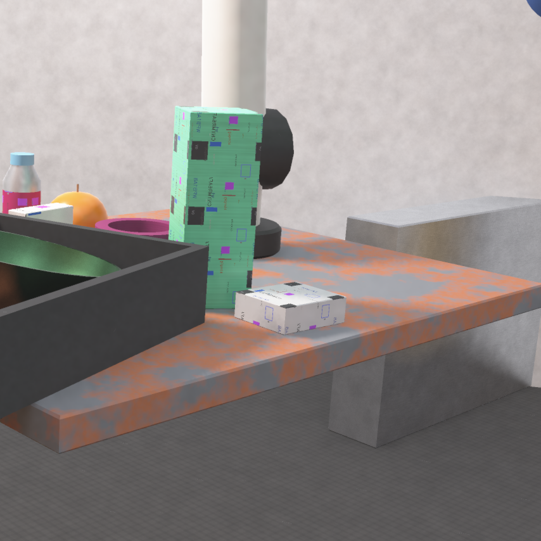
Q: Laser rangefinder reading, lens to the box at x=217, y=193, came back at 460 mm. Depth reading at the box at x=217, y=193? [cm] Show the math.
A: Depth ≈ 46.0 cm (given)
There's nothing to calculate: the depth is 46.0 cm.
